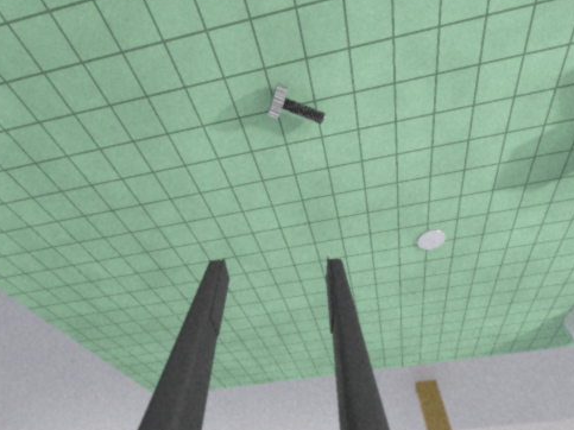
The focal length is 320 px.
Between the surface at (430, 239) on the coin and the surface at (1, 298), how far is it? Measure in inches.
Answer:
My estimate is 93.9 in.
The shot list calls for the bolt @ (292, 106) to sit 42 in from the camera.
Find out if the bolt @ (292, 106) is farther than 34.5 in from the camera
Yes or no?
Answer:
No
